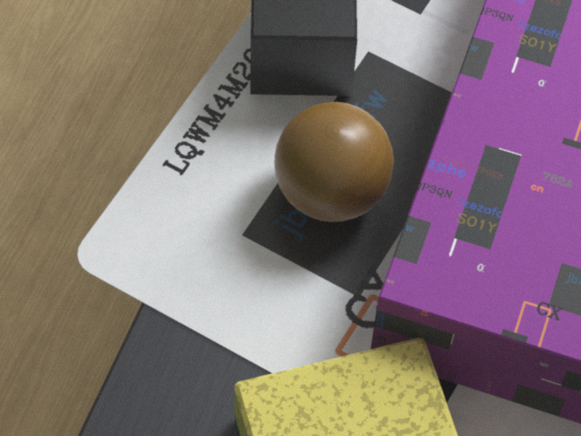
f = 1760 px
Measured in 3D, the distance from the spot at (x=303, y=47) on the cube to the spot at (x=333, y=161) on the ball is 0.071 m.
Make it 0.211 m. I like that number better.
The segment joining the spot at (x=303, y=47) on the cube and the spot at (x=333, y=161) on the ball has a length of 0.071 m.
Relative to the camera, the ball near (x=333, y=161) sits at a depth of 0.806 m.
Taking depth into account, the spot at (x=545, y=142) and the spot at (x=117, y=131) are 0.877 m apart.
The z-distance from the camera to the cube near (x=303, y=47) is 0.848 m.
